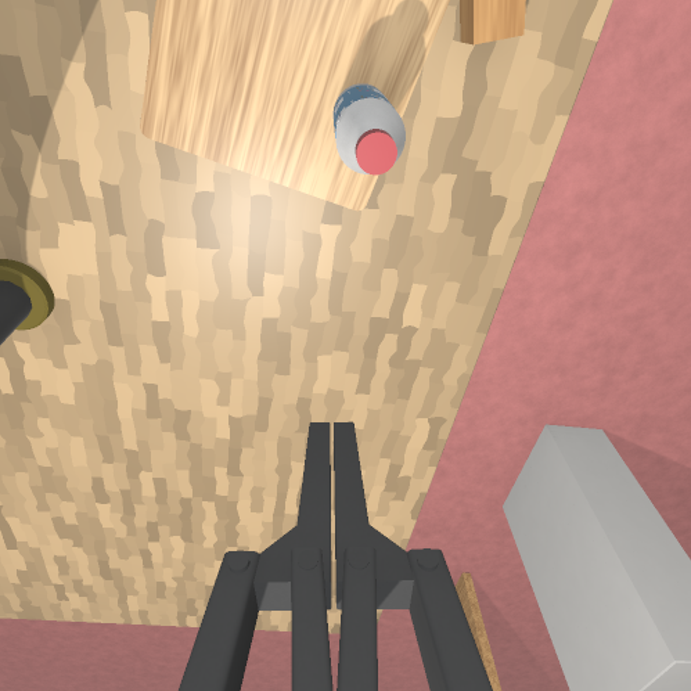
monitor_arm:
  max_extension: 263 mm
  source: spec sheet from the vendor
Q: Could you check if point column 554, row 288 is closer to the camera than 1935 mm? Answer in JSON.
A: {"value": true}
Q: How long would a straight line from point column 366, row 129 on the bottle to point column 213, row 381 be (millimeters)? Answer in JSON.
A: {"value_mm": 433}
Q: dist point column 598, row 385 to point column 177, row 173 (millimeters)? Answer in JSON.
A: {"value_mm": 1843}
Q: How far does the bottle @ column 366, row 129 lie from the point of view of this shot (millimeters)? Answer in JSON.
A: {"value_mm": 353}
